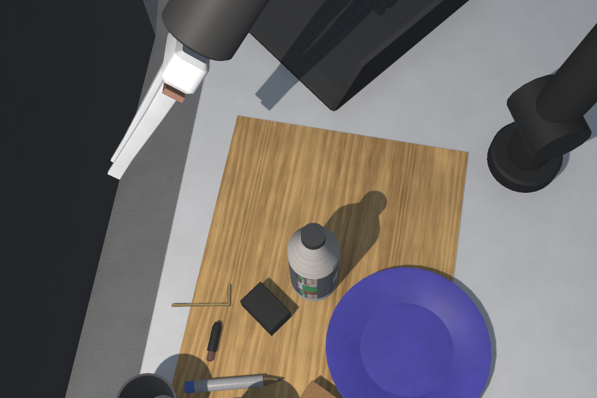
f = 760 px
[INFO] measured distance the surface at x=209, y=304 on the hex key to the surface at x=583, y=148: 61 cm
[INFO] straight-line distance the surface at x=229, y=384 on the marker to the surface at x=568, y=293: 49 cm
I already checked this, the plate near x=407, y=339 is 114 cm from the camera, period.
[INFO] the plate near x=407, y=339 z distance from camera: 114 cm
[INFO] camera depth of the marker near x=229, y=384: 111 cm
